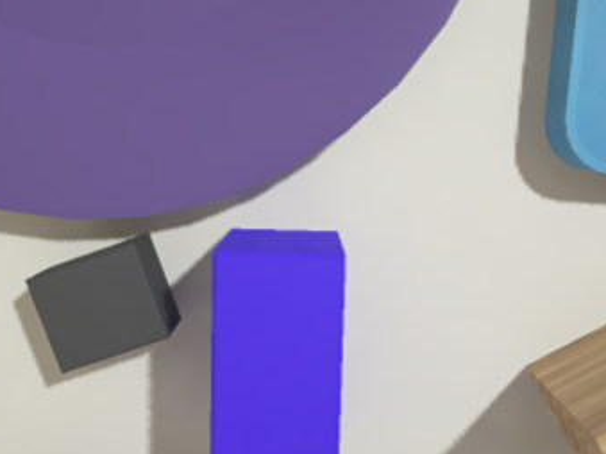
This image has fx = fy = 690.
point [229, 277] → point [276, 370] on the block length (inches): 1
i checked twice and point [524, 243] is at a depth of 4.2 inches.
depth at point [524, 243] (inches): 4.2
